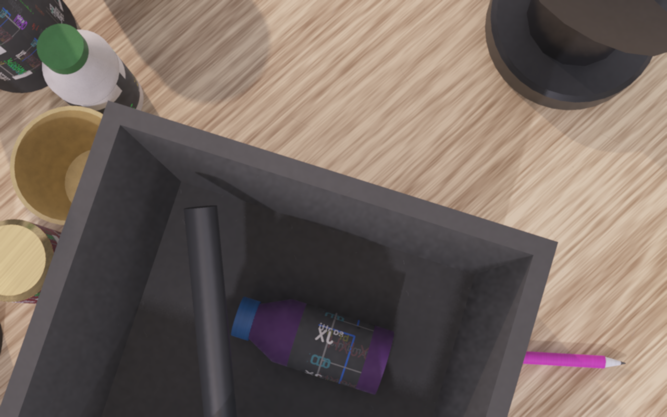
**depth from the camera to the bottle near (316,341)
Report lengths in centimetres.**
68.8 centimeters.

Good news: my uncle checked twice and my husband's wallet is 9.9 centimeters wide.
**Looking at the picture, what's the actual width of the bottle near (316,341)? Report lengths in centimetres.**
4.7 centimeters.

